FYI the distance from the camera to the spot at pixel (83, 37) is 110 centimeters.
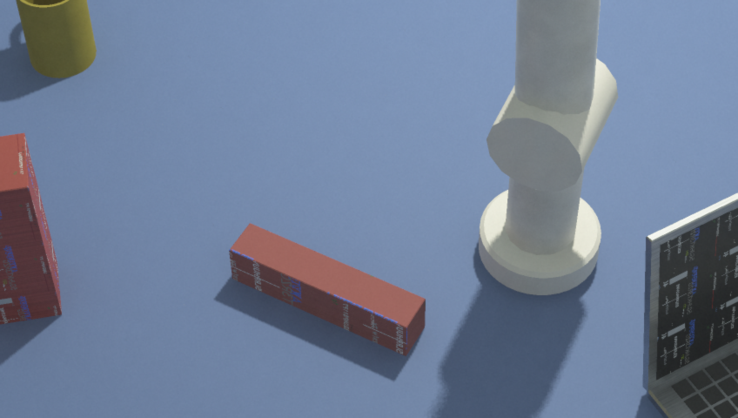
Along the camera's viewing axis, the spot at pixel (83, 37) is 110 centimeters out.
